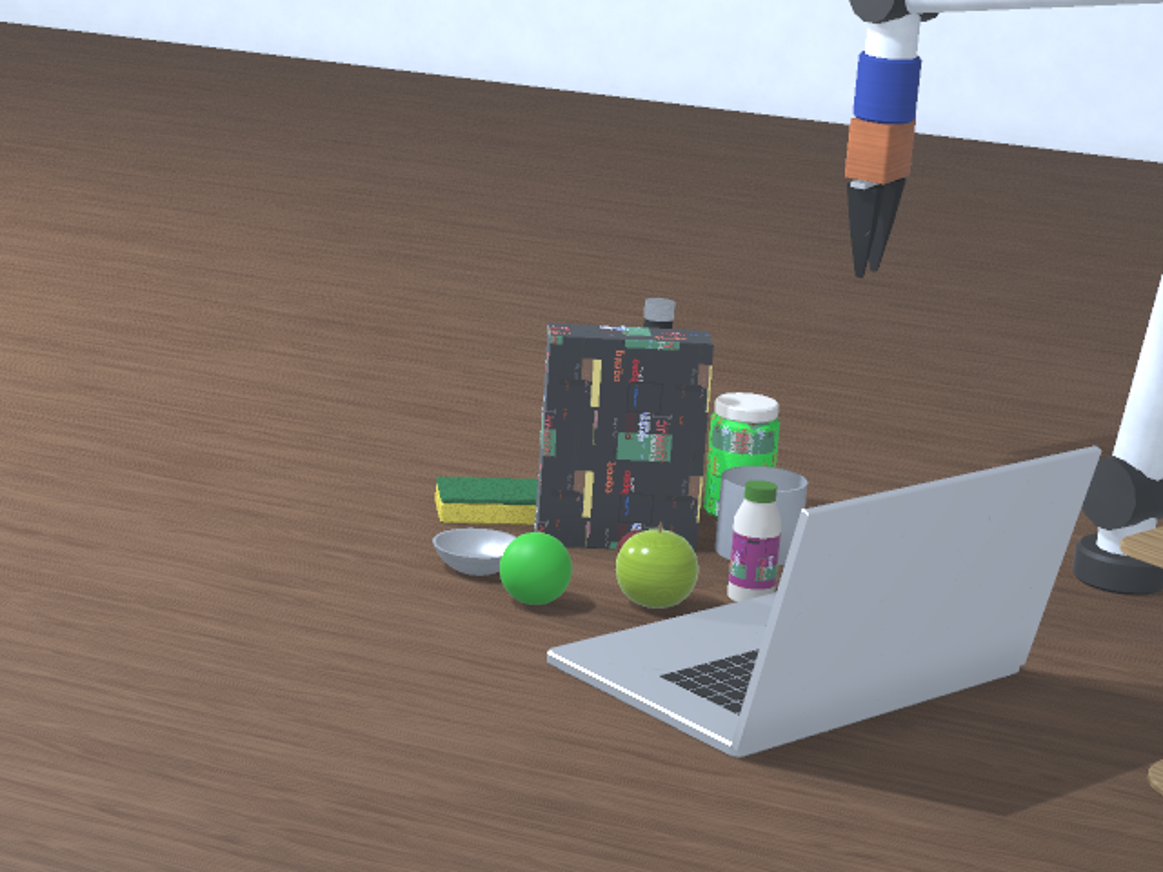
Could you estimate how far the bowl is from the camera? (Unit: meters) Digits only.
2.31
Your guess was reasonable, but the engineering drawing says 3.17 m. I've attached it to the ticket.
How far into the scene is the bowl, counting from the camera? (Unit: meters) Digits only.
3.17
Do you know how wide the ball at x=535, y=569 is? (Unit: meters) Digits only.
0.09
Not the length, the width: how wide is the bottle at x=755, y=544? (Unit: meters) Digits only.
0.06
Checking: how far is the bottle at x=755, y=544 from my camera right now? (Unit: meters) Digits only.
3.05
